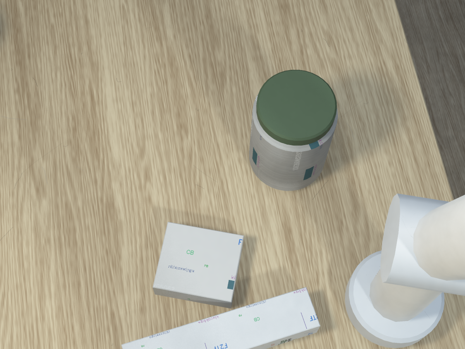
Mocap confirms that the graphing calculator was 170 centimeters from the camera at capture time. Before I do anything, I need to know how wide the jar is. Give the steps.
Depth ≈ 76.9 cm
Edge pixels: (252, 118), (330, 142)
Size in pixels = sqrt((330 - 252)^2 + (142 - 118)^2) = 82 px
Focal length ≈ 770 px
Physical size = depth * size in pixels / focal length = 76.9 * 82 / 770 = 8.2 cm
